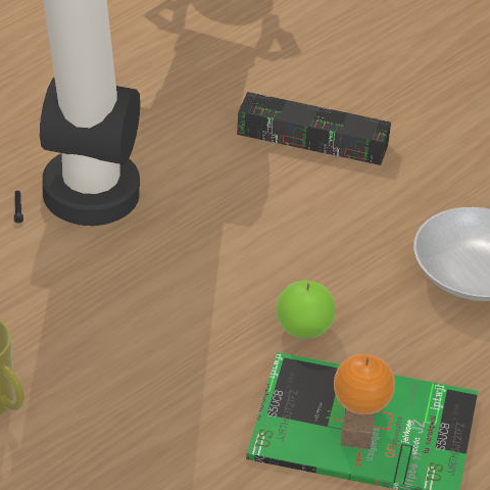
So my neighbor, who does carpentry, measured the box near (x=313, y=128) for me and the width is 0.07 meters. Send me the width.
0.07 meters

